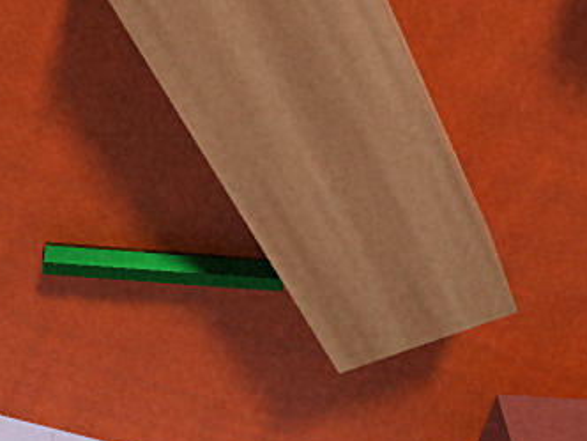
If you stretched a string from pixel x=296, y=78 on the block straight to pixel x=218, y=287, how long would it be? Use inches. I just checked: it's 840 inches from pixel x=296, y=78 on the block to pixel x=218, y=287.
840 inches can't be right. It looks like about 2.7 inches.

